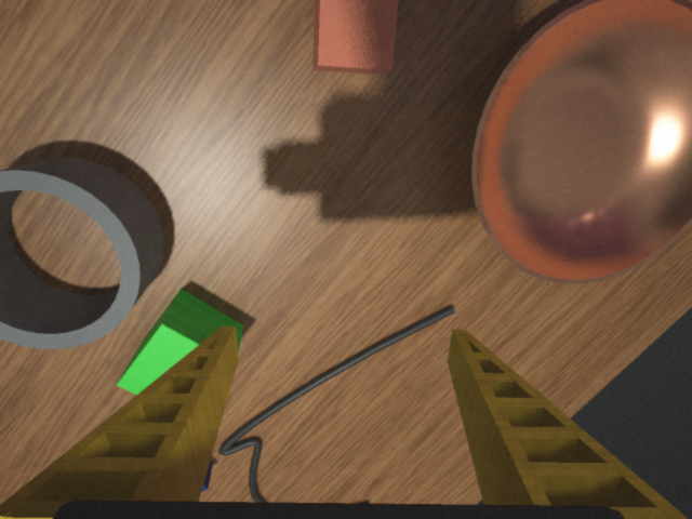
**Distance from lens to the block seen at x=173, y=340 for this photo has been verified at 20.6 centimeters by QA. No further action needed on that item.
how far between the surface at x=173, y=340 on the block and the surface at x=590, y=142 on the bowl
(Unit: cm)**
About 24.8 cm

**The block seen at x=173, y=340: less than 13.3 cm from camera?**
No

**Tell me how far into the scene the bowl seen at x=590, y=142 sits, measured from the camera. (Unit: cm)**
About 24.1 cm

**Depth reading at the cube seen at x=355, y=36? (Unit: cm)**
About 17.9 cm

